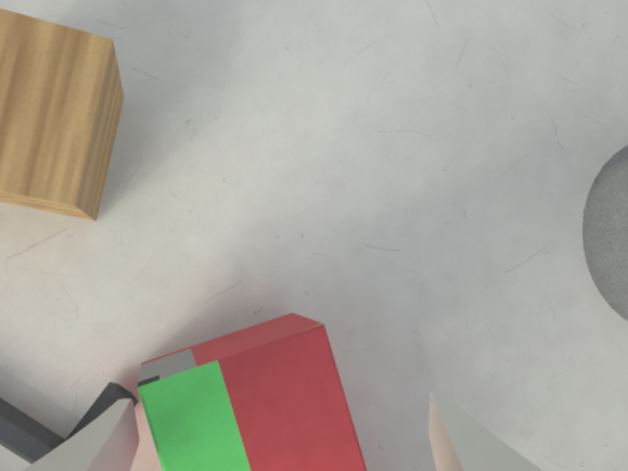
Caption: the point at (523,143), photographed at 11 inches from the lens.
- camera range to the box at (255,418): 7.5 inches.
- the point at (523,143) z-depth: 11 inches.
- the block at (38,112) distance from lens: 6.6 inches.
